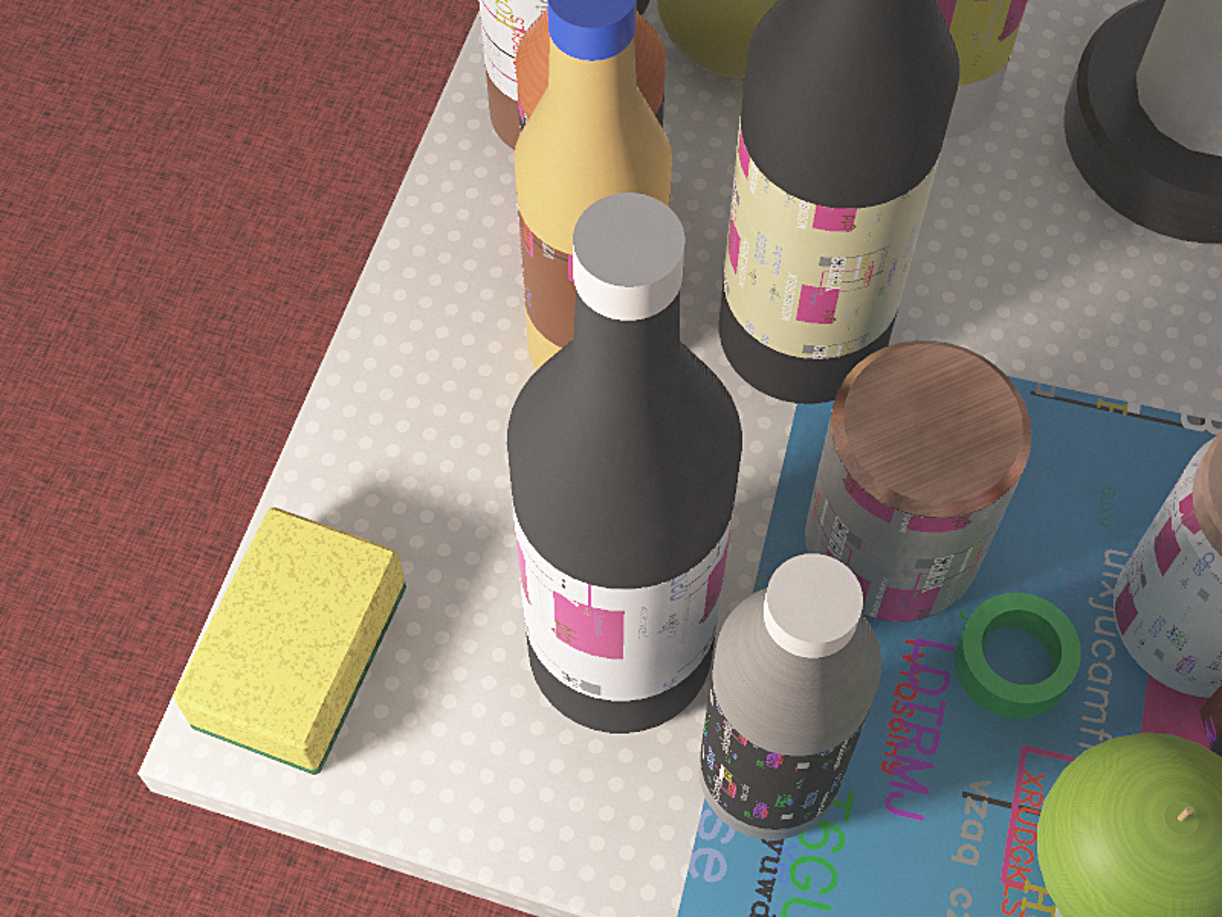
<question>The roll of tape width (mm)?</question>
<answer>46 mm</answer>
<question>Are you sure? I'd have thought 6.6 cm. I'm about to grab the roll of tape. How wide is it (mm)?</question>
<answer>46 mm</answer>
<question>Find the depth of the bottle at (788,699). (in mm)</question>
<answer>605 mm</answer>
